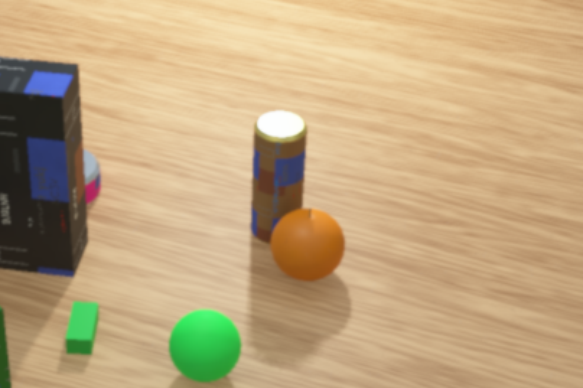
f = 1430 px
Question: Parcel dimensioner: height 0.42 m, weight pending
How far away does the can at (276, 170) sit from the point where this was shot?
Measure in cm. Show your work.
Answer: True span ≈ 11.8 cm
Edge pixels: (274, 227), (281, 113)
Apparent span = √((281 - 274)² + (227 - 113)²) = 114 px
Depth = focal length · true span / apparent span = 1430 · 11.8 / 114 = 148.0 cm
